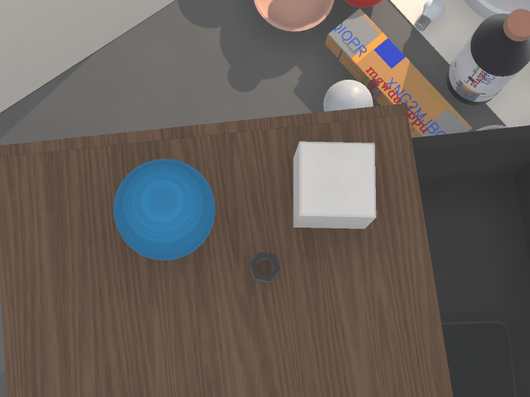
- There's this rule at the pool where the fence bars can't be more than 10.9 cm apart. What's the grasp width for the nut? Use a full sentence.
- The span of the nut from edge to edge is 1.6 cm.
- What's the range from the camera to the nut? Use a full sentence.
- The z-distance from the camera to the nut is 55.8 cm.
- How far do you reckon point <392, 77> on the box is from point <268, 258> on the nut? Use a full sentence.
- As the crow flies, point <392, 77> on the box to point <268, 258> on the nut is 58.5 cm.
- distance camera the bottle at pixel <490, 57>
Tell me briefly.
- The bottle at pixel <490, 57> sits 99.7 cm from the camera.
